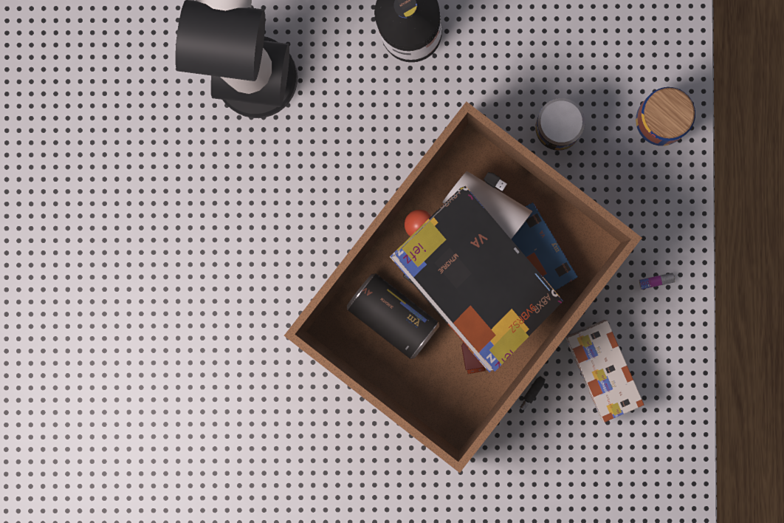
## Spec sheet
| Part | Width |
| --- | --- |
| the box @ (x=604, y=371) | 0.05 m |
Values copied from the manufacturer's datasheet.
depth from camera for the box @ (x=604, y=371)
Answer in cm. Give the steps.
True size = 5.0 cm (as stated)
Endpoints: (584, 379), (624, 362)
Size in pixels = √((624 − 584)² + (379 − 362)²) = 43 px
Focal length ≈ 2280 px
Depth = focal length × true size / size in pixels = 2280 × 5.0 / 43 = 265.1 cm
